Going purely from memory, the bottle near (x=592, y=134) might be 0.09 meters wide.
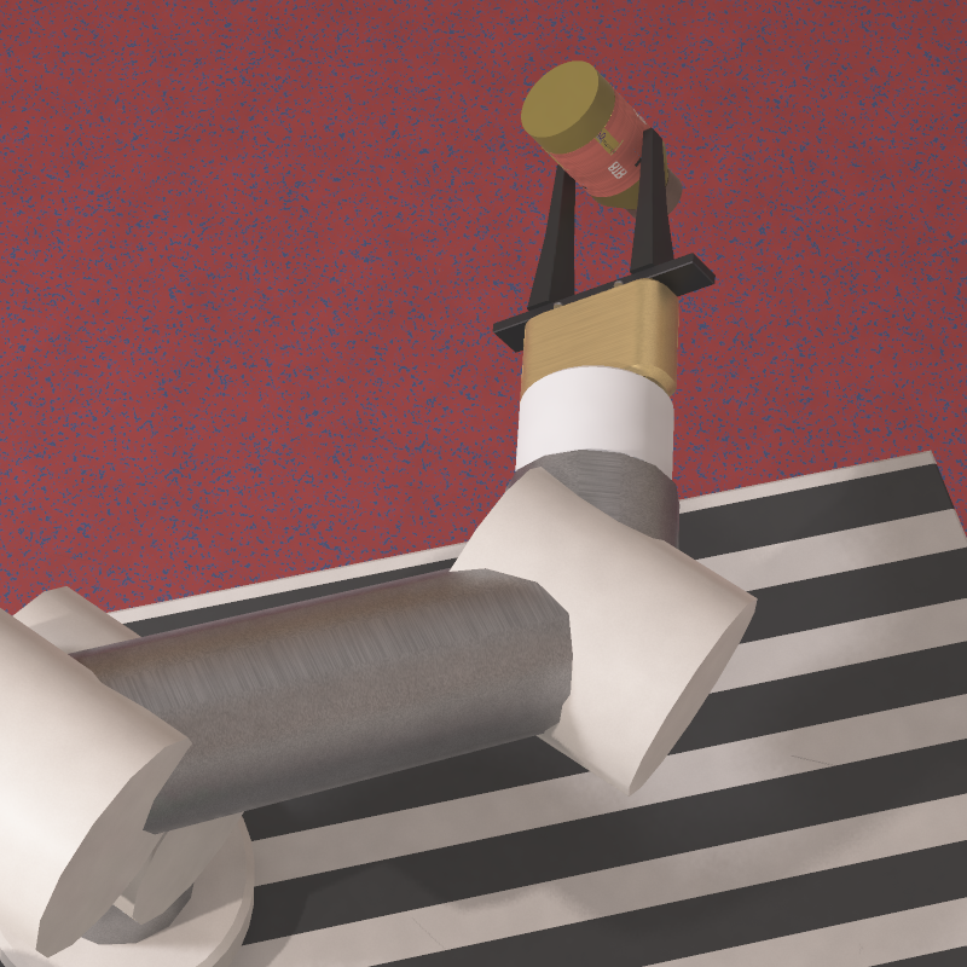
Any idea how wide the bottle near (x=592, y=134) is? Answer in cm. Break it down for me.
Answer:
Depth ≈ 128.1 cm
Opposite edges: (565, 170), (630, 105)
Span in the image = √((630 − 565)² + (170 − 105)²) = 92 px
Focal length ≈ 2600 px
True span = depth × span in the image ÷ focal length = 128.1 × 92 ÷ 2600 = 4.5 cm
